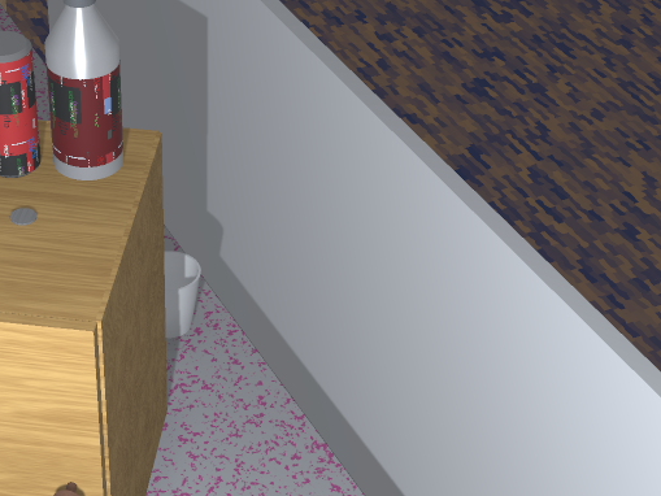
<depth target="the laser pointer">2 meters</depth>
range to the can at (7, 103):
1.4 meters
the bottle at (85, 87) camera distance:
1.4 meters
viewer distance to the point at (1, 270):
1.3 meters
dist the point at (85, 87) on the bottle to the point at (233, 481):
0.5 meters
